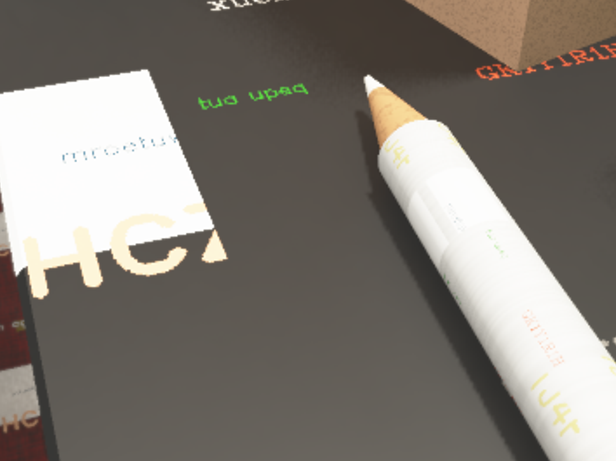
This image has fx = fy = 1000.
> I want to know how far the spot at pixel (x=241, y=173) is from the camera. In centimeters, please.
roughly 23.3 centimetres
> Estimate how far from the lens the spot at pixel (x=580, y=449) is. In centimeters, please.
roughly 15.7 centimetres
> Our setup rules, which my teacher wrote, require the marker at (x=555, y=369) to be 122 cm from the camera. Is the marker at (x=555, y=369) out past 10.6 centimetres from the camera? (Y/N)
Y
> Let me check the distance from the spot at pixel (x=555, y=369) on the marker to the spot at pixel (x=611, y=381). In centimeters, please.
roughly 0.9 centimetres
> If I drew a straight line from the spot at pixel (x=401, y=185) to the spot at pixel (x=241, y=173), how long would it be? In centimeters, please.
roughly 4.1 centimetres
